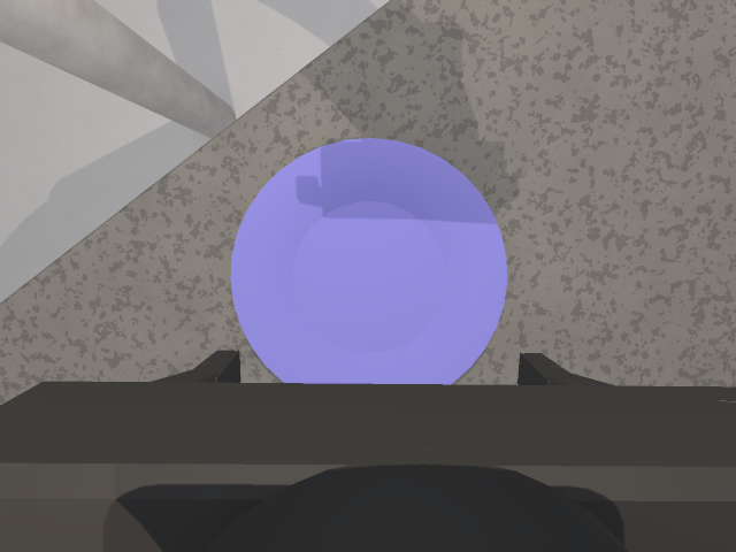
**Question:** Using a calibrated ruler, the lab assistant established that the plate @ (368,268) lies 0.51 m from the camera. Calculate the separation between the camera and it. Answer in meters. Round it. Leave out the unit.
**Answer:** 0.51

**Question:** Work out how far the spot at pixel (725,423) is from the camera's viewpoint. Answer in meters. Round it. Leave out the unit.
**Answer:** 0.09

